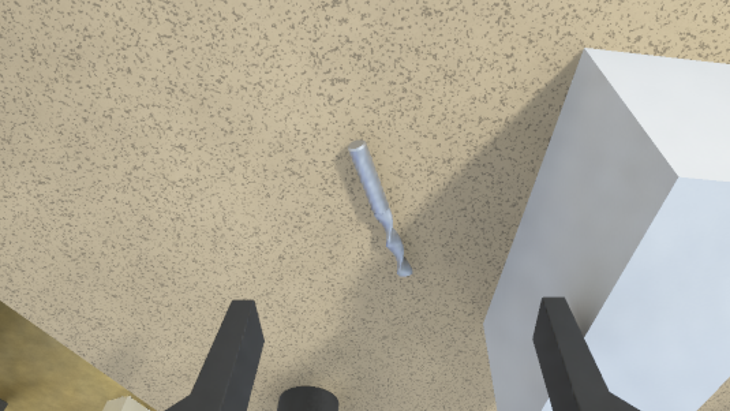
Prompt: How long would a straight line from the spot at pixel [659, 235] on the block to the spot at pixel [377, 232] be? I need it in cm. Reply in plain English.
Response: As the crow flies, the spot at pixel [659, 235] on the block to the spot at pixel [377, 232] is 10.7 cm.

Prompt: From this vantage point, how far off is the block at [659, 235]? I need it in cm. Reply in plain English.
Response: The block at [659, 235] is at a depth of 10.4 cm.

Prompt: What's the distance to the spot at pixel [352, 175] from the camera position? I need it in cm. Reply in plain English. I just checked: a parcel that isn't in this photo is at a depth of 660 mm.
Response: The camera is separated from the spot at pixel [352, 175] by 17.7 cm.

